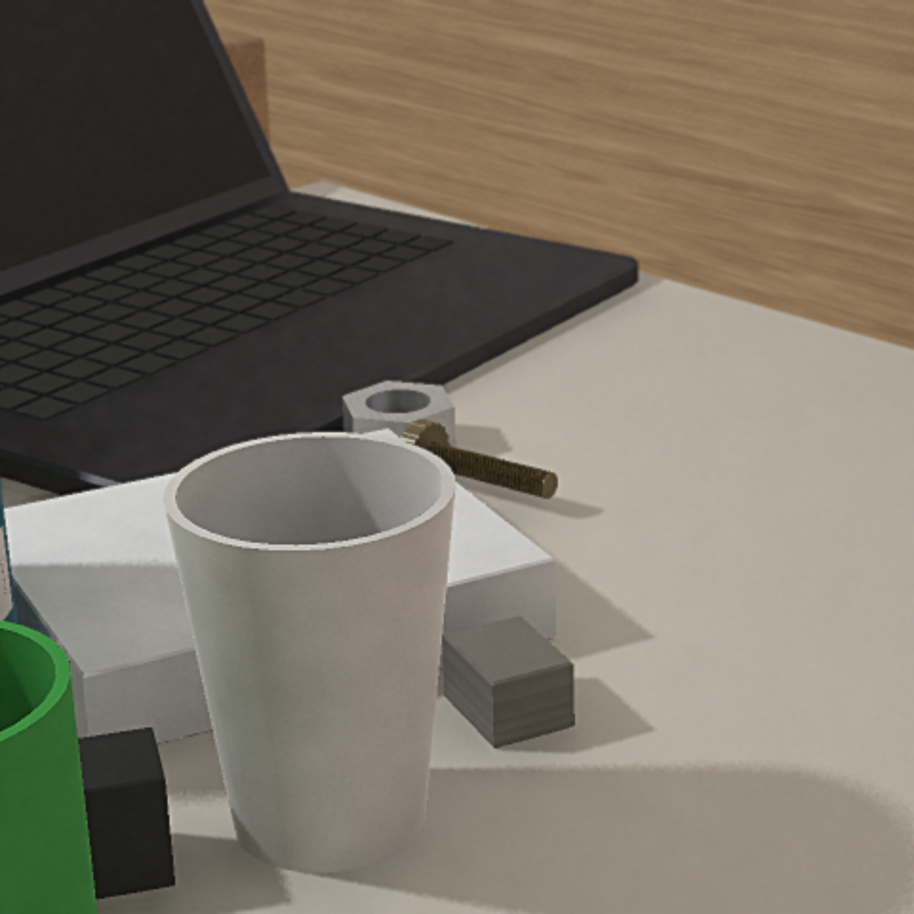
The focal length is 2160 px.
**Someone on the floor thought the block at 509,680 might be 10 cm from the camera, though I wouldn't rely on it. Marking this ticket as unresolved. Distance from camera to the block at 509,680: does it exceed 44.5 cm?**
yes

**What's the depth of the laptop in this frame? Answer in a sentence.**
Relative to the camera, the laptop sits at a depth of 99.2 cm.

